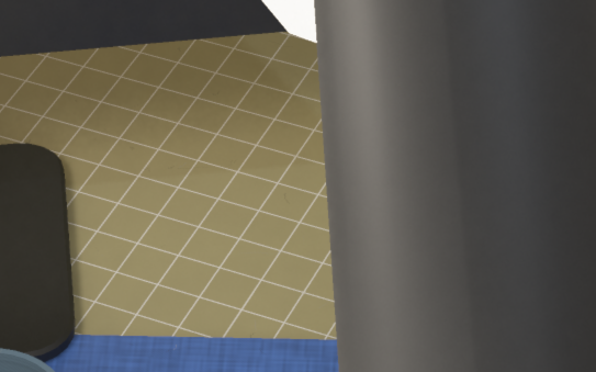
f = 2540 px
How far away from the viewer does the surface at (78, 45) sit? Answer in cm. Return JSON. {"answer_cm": 127.6}
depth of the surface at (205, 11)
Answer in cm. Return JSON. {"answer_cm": 127.1}
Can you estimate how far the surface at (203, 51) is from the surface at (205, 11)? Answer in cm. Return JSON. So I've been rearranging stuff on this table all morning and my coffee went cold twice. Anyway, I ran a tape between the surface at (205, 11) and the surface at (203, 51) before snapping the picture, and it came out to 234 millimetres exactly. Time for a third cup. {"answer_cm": 23.4}
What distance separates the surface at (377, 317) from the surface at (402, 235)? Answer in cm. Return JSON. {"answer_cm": 2.3}
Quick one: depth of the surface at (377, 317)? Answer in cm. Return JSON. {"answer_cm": 67.5}
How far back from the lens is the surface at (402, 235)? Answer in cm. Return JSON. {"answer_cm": 67.5}
